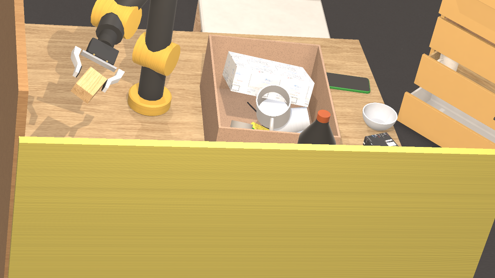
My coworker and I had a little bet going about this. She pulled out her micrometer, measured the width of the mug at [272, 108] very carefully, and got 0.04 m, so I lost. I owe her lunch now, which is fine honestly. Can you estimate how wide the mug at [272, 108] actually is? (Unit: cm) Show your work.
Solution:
Actual size = 4.0 cm (your figure)
So the width is 4.0 cm.
